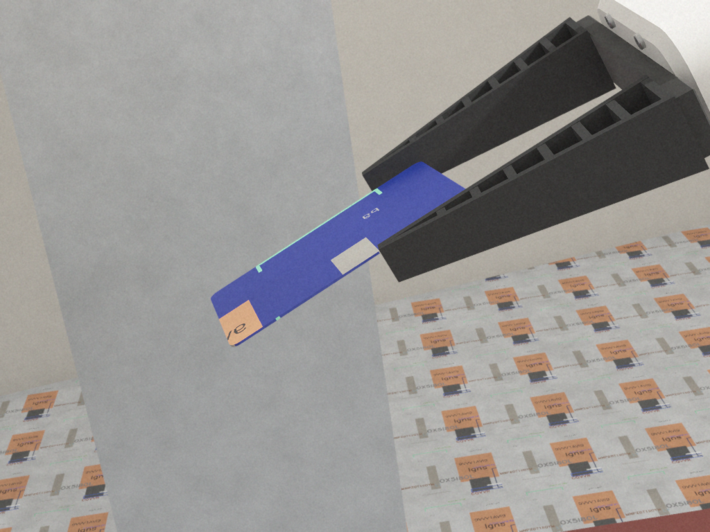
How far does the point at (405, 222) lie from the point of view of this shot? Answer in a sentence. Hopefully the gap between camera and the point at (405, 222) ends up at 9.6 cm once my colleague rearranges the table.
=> Its depth is about 37 cm.
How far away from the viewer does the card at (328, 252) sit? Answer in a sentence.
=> That's 38.4 cm.
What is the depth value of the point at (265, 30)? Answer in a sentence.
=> The camera is 159.8 cm from the point at (265, 30).
